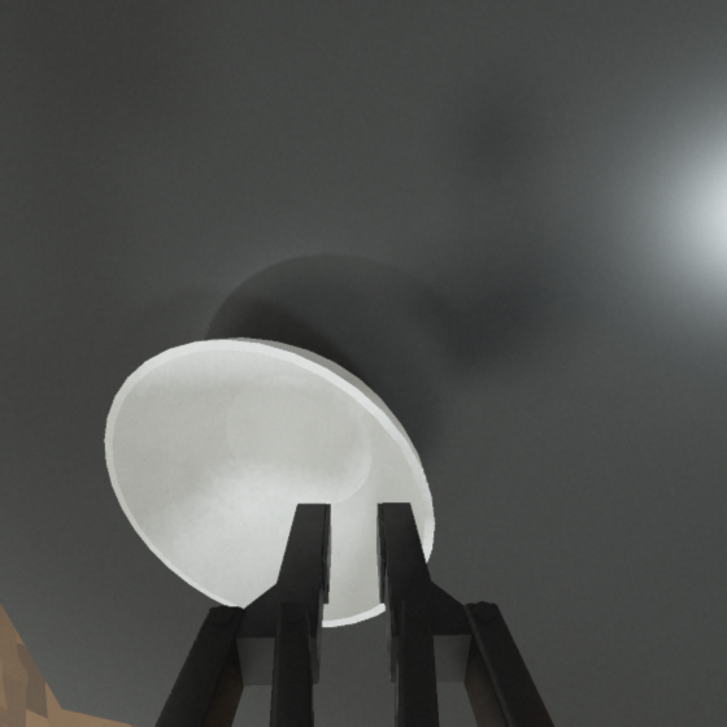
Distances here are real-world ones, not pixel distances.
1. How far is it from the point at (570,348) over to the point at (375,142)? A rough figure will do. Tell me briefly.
Somewhere around 4 inches.
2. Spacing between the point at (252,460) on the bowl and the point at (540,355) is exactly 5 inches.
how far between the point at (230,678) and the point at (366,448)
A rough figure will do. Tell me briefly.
It comes to 4 inches.
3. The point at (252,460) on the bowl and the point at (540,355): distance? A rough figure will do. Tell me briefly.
5 inches
